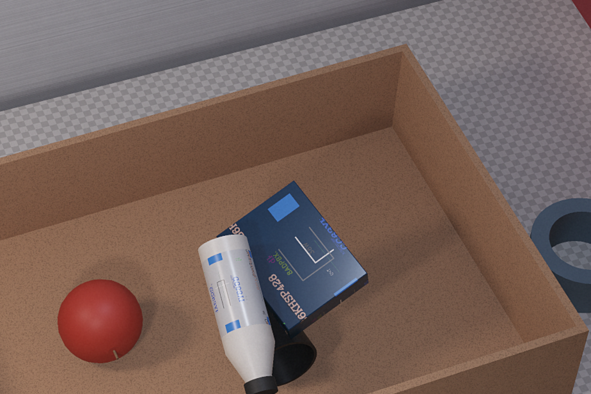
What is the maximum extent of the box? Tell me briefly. Approximately 0.4 ft.
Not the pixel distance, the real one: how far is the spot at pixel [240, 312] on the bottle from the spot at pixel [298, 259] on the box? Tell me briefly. About 0.3 ft.
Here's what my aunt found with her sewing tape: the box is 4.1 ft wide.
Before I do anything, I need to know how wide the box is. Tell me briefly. 4.1 ft can't be right. It looks like about 0.3 ft.
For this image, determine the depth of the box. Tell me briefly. The depth is 6.8 ft.
